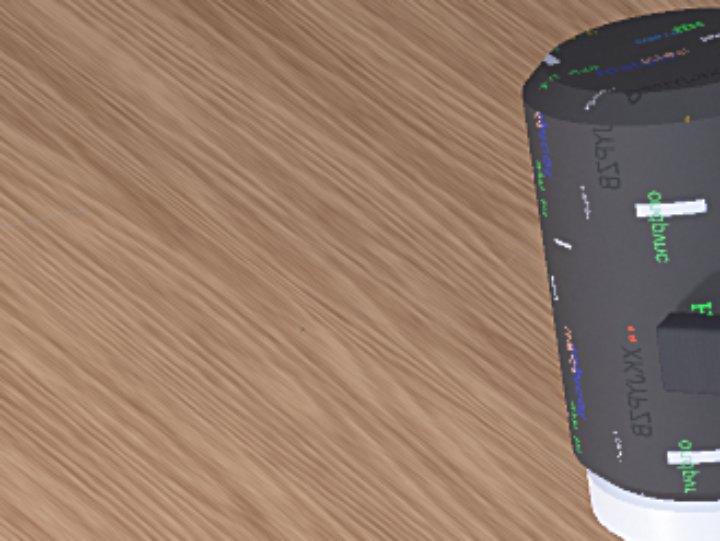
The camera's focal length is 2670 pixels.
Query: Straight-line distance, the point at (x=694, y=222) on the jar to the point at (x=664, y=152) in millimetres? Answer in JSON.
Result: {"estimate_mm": 19}
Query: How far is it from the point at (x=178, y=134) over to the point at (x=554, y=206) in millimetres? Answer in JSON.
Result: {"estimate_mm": 369}
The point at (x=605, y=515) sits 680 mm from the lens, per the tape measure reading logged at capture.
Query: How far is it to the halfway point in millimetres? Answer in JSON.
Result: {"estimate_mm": 340}
